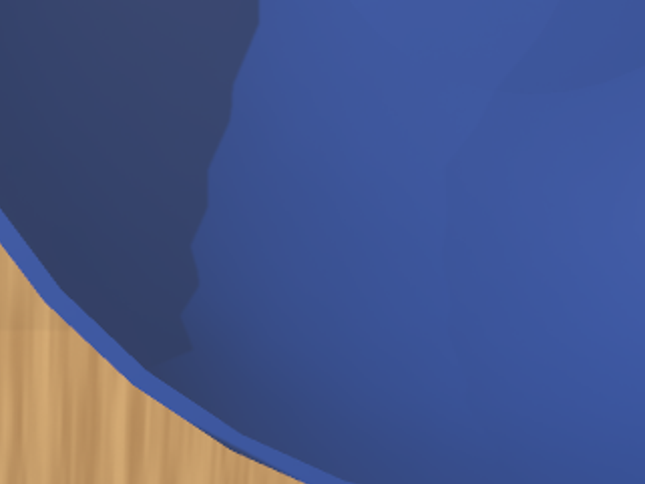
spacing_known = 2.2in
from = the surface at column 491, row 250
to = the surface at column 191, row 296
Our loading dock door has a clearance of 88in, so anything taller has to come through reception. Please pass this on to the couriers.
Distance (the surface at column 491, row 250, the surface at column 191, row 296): 2.2in.
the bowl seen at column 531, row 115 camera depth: 8.3in.
